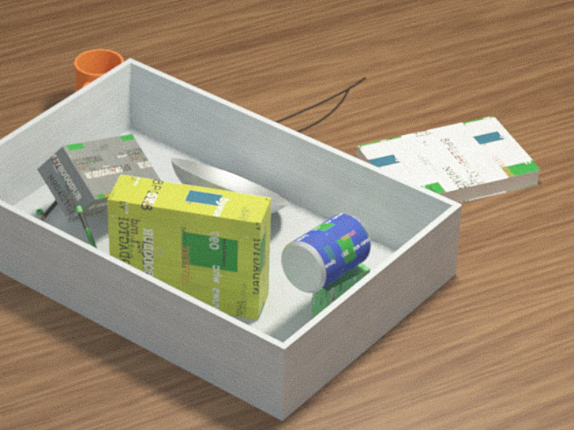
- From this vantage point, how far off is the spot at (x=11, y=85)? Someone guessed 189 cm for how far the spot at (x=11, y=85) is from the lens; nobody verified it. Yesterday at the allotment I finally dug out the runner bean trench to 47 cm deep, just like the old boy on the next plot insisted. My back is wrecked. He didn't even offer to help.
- The spot at (x=11, y=85) sits about 341 cm away.
